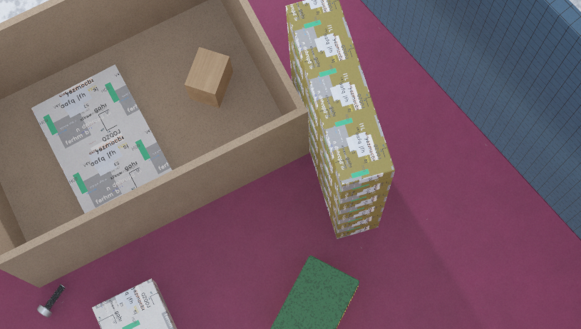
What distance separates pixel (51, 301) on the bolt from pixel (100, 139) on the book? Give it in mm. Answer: 213 millimeters.
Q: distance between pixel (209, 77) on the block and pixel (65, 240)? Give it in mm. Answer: 278 millimeters.
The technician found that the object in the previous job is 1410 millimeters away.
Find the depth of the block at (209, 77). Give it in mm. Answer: 1209 millimeters.
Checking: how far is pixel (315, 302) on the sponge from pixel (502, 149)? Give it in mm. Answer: 417 millimeters.
